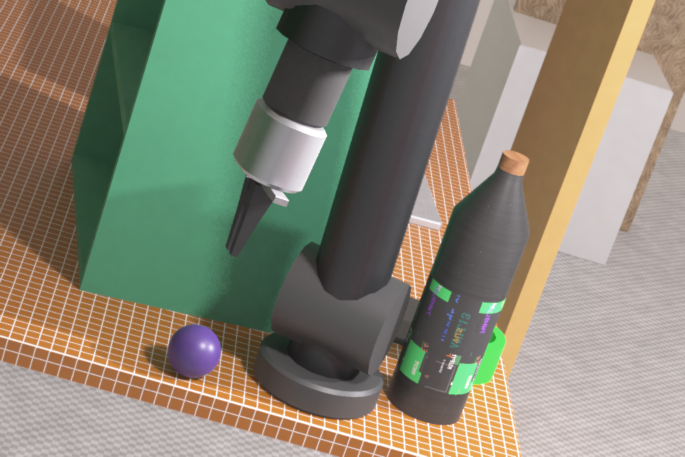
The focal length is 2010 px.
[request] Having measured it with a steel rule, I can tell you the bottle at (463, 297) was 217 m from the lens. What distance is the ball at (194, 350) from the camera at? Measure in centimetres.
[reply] approximately 211 centimetres
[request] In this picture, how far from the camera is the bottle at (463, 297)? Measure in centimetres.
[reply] Roughly 217 centimetres. The 217 m figure must have the wrong number or unit.
